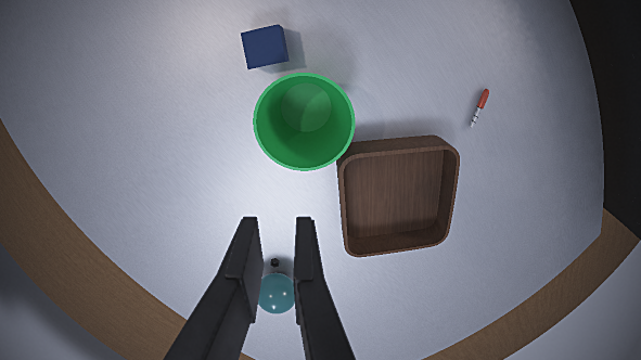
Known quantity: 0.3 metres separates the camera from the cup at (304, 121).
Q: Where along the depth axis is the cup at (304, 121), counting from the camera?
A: 0.3 metres.
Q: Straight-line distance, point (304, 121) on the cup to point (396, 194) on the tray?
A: Around 0.154 metres.
